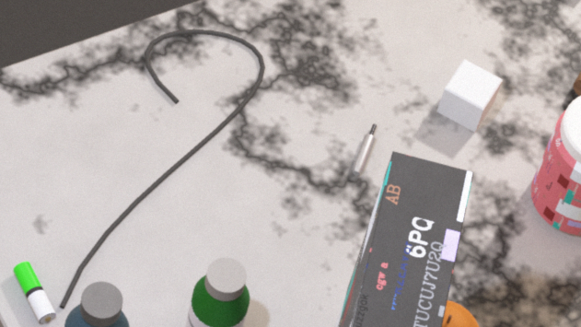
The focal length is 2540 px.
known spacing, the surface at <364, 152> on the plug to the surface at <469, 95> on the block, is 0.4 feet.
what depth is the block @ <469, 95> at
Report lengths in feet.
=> 8.4
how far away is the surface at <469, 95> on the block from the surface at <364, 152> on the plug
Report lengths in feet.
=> 0.4
